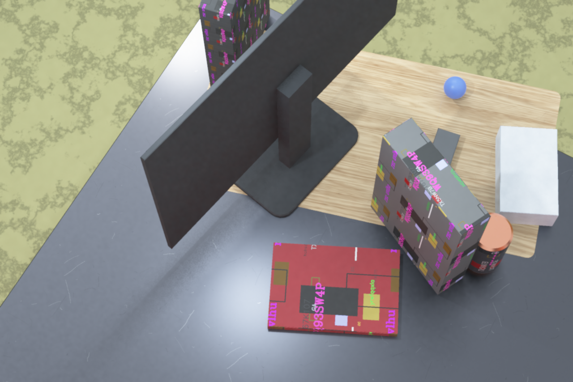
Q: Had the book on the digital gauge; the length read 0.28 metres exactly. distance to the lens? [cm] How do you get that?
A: Physical size ≈ 28.0 cm, as given
Opposite edges: (270, 285), (398, 293)
Apparent size = √((398 - 270)² + (293 - 285)²) = 128 px
Focal length ≈ 1120 px
Depth = focal length · physical size / apparent size = 1120 · 28.0 / 128 = 245.0 cm
